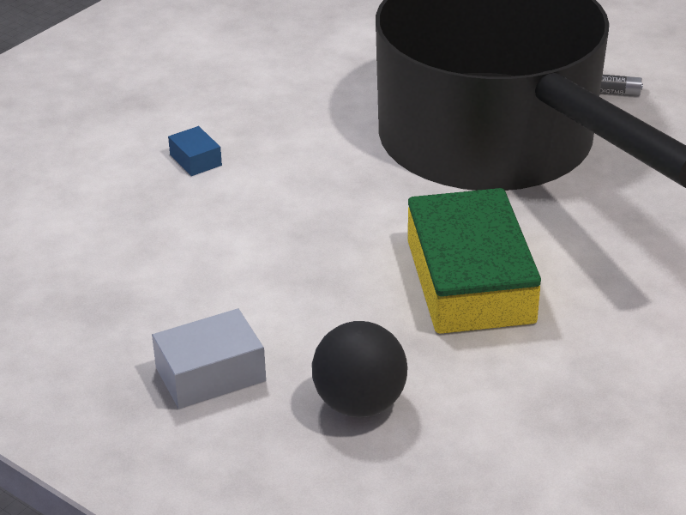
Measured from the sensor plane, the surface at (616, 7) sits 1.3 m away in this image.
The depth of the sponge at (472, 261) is 0.944 m.
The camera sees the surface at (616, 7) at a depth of 1.3 m.
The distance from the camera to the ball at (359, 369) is 0.847 m.
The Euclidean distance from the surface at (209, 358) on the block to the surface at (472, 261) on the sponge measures 0.187 m.
